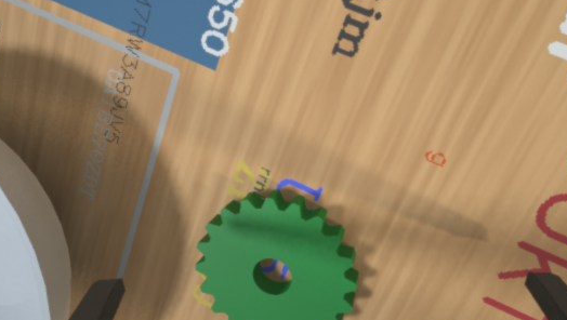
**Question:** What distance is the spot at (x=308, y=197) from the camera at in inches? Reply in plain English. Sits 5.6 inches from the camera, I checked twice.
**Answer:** 5.6 inches, going by the figure you gave.

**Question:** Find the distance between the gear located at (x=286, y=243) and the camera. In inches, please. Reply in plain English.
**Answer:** The depth is 5.5 inches.

